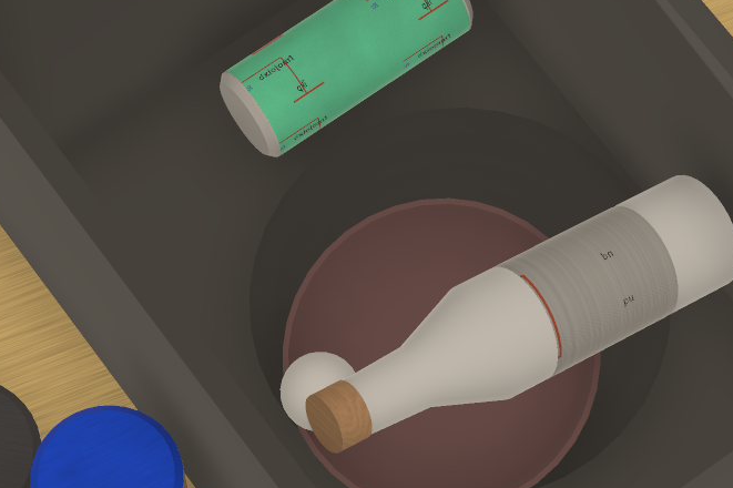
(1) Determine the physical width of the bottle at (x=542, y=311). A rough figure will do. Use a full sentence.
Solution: Measured across, the bottle at (x=542, y=311) comes to 6 cm.
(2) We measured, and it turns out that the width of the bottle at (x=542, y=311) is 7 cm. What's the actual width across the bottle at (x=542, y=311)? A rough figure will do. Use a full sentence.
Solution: Width-wise, the bottle at (x=542, y=311) comes in at 7 cm.
